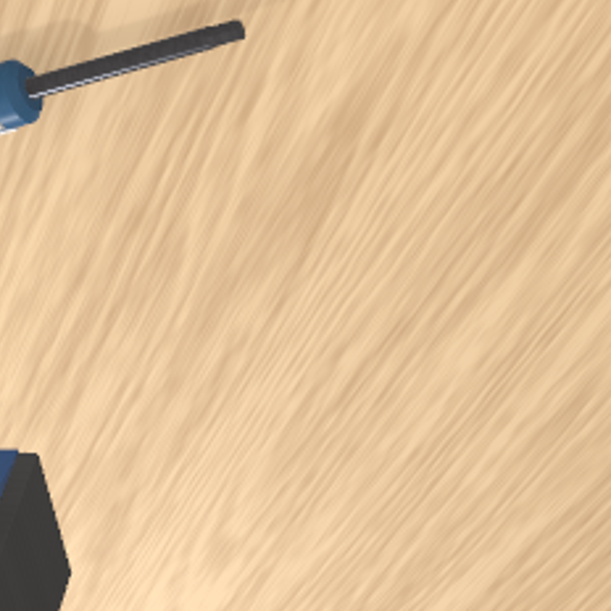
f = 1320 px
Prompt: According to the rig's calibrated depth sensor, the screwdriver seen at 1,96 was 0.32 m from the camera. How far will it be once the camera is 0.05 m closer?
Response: 0.27 m.

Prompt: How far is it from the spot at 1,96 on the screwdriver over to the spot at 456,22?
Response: 0.11 m.

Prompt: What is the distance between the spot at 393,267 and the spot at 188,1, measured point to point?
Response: 0.09 m.

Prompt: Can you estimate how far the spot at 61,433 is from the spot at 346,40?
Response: 0.17 m.

